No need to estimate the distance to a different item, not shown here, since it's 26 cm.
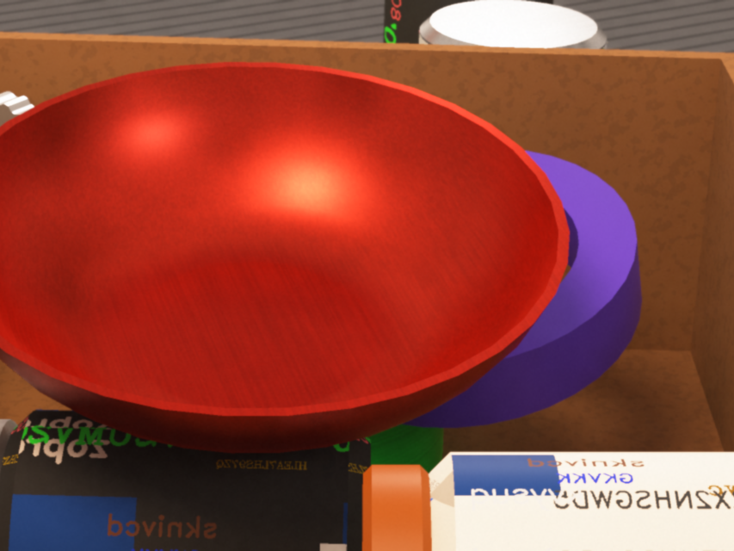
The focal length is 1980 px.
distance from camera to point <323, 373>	55.3 cm
